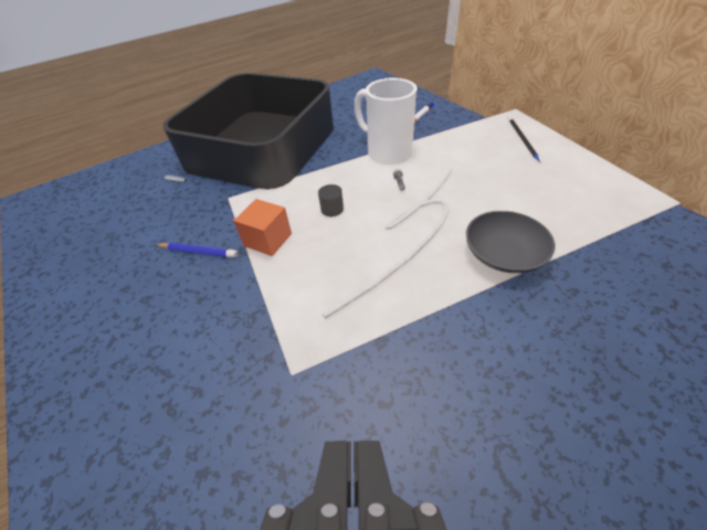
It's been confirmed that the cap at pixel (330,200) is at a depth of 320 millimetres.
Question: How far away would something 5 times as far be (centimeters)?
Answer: 160 centimetres

